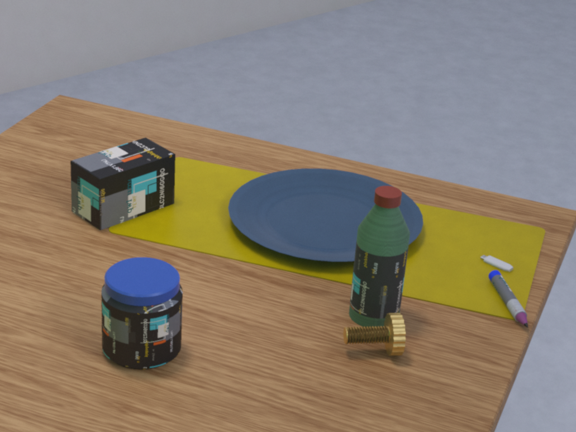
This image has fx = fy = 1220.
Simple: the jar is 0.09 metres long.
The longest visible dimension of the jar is 0.09 metres.
